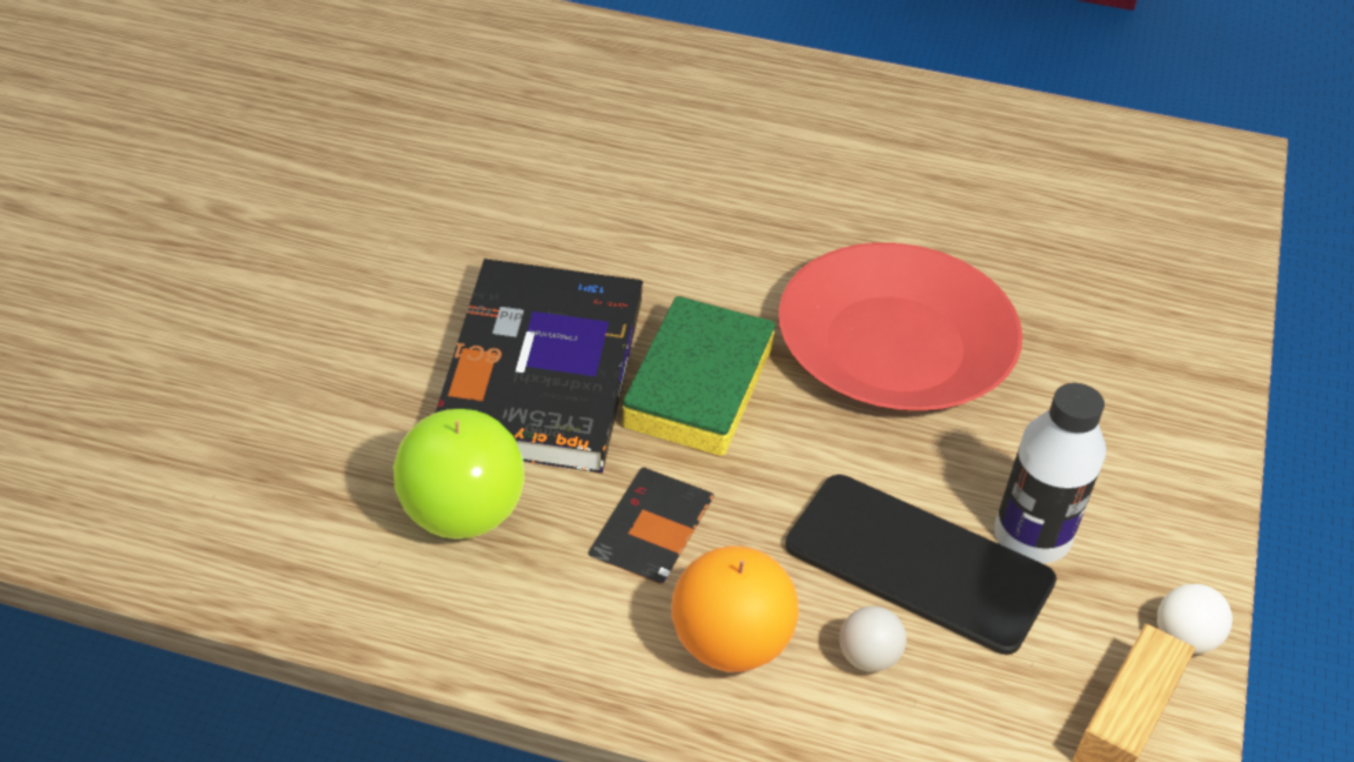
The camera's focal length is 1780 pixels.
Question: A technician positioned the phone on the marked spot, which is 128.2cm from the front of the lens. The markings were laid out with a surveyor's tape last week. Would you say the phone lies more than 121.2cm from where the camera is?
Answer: Yep

